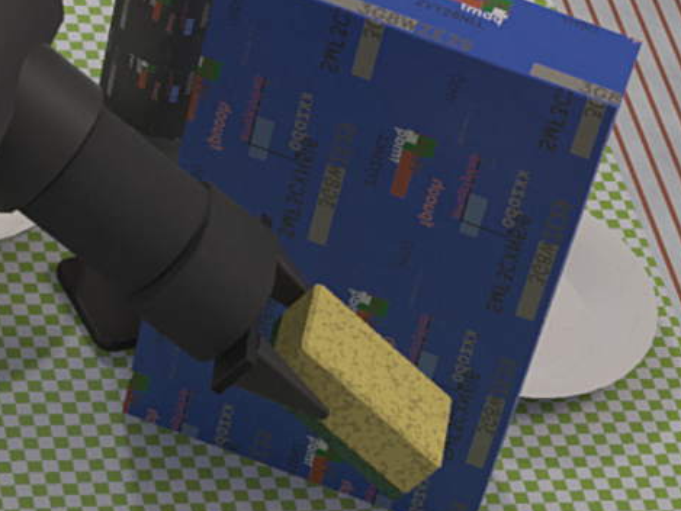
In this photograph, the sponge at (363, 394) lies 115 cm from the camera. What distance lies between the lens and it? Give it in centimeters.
115 cm.

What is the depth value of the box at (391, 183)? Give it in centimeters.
About 123 cm.

